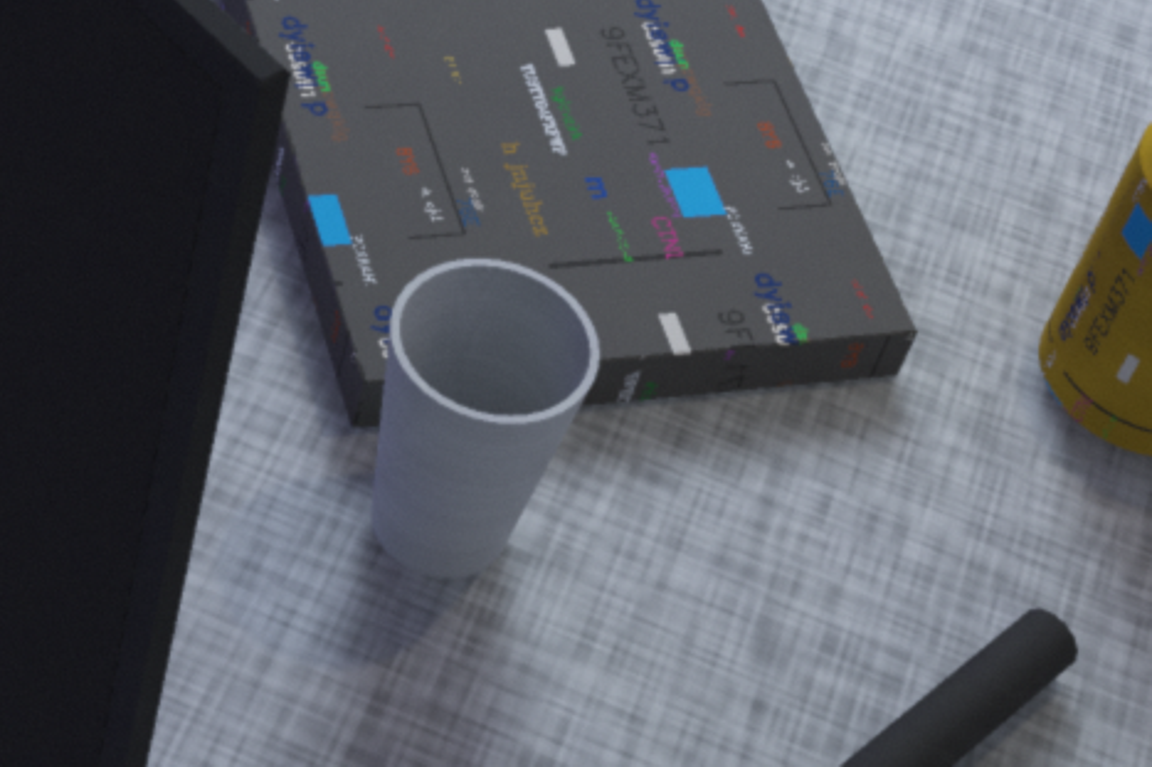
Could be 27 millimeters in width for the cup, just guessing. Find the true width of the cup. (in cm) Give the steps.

Distance from the camera ≈ 101.5 cm
Edges: (386, 374), (549, 461)
Apparent size = √((549 - 386)² + (461 - 374)²) = 185 px
Focal length ≈ 2980 px
True size = distance from the camera · apparent size / focal length = 101.5 · 185 / 2980 = 6.3 cm
